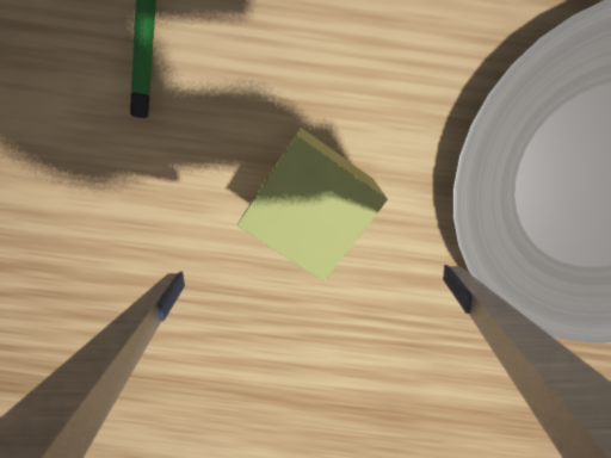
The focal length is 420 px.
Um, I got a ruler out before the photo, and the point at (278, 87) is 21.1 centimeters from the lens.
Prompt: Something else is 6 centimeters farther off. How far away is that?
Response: Going by the figure you gave, it's 27.1 centimeters.

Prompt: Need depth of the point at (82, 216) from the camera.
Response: The depth is 23.4 centimeters.

